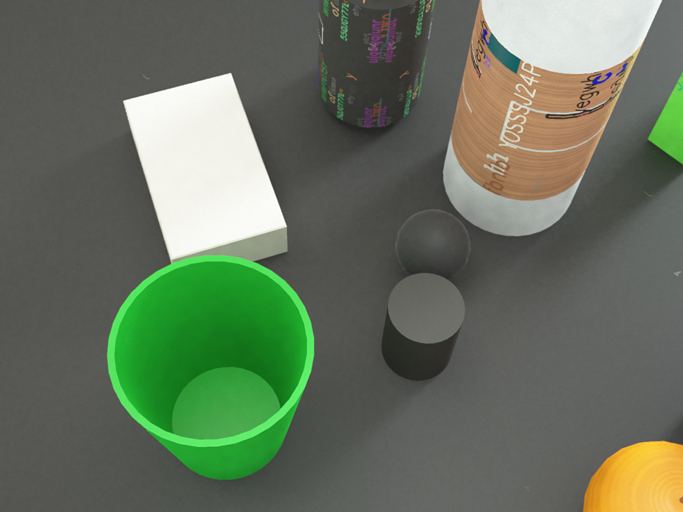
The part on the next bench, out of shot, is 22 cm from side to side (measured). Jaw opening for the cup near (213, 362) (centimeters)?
8.9

